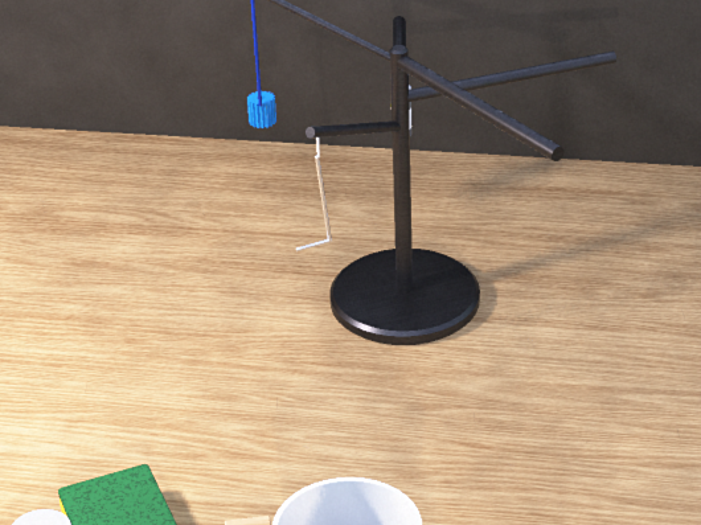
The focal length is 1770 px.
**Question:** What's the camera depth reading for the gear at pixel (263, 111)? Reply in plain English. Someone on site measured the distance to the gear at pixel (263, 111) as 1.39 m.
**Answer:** That's 1.39 m.

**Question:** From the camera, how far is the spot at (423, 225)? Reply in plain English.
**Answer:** 1.54 m.

